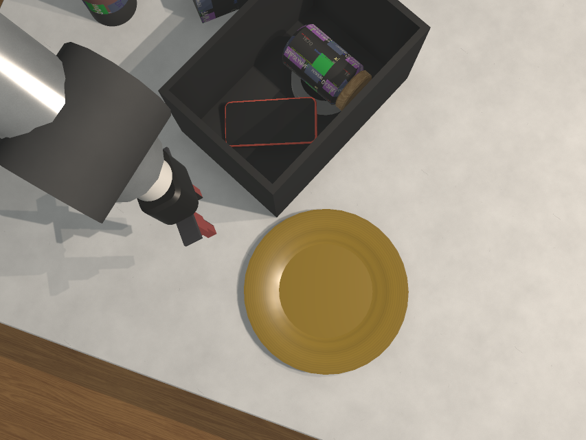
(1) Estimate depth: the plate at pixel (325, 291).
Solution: I'd estimate 91.3 cm.
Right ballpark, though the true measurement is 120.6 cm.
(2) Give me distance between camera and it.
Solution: Depth: 120.6 cm.
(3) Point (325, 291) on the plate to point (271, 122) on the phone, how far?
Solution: I get 35 cm.
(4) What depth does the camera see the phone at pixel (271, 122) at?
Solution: Depth: 122.5 cm.
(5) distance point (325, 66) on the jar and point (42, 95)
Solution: I get 63.4 cm.
